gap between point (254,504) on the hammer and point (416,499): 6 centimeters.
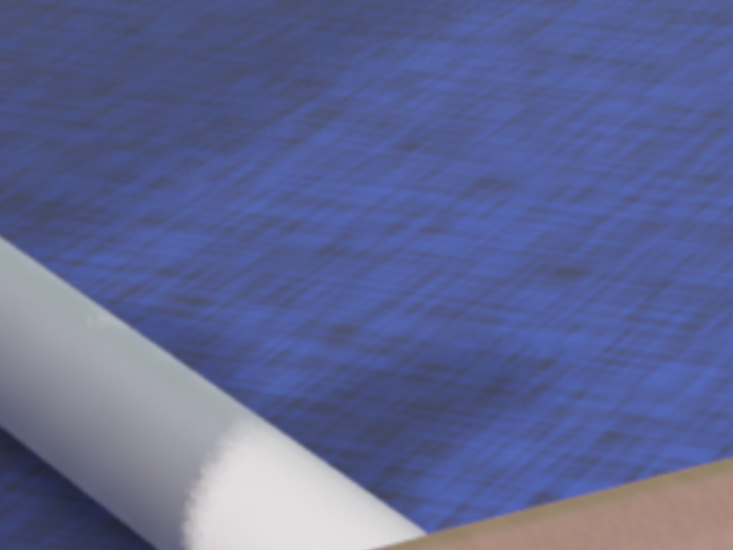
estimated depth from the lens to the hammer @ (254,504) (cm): 54
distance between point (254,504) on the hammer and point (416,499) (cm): 6
